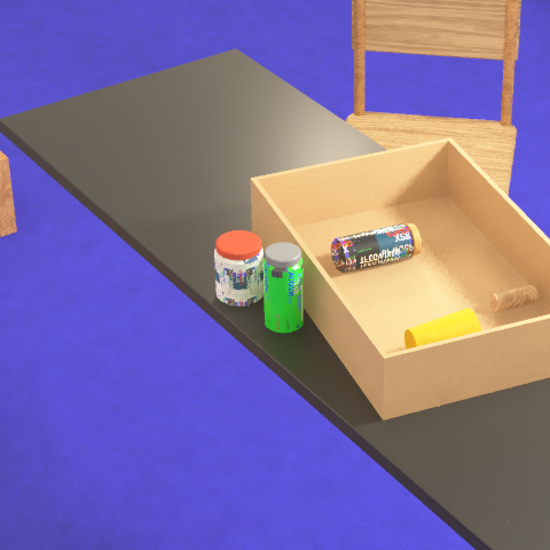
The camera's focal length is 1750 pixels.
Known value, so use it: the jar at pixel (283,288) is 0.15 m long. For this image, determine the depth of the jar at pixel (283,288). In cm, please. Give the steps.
True size ≈ 15.0 cm (your figure)
Edge pixels: (282, 242), (284, 332)
Size in pixels = √((284 - 282)² + (332 - 242)²) = 90 px
Depth = focal length · true size / size in pixels = 1750 · 15.0 / 90 = 291.7 cm
